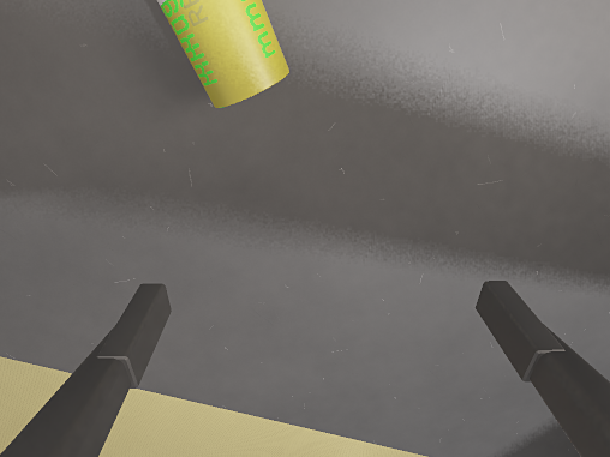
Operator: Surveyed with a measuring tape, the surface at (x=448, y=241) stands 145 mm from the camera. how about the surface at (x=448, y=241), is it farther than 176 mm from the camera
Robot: no
